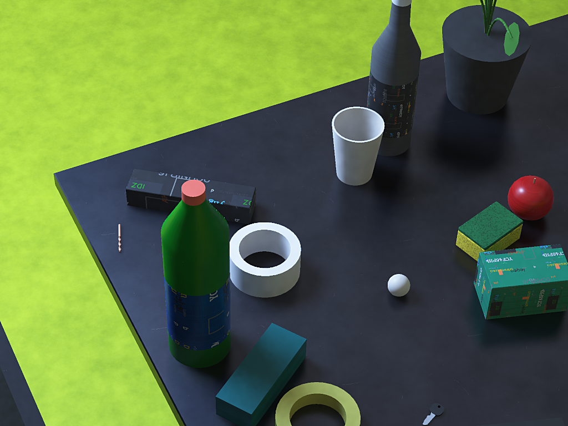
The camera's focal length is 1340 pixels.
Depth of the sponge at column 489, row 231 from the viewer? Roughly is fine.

2 m.

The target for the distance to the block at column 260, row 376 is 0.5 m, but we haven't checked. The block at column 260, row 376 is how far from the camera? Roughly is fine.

1.8 m.

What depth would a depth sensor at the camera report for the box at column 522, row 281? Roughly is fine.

1.9 m.

